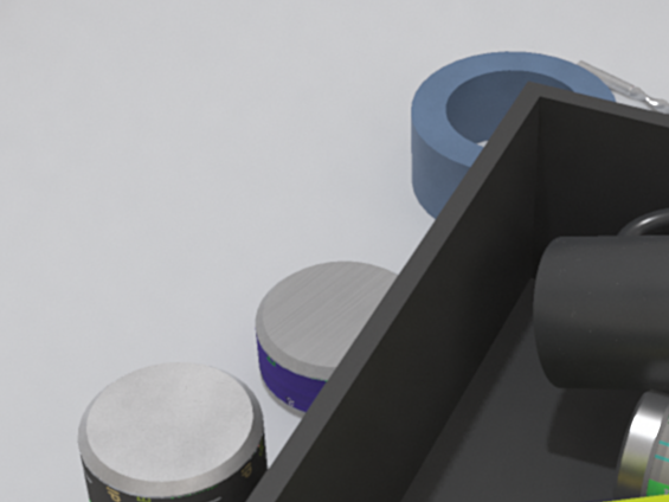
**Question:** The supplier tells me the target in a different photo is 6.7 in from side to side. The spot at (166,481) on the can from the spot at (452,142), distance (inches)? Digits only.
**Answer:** 12.8

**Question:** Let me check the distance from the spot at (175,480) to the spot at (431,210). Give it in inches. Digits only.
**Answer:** 12.9

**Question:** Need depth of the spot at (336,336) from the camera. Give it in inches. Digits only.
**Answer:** 33.1

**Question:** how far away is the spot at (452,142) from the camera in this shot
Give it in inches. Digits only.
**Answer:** 36.8

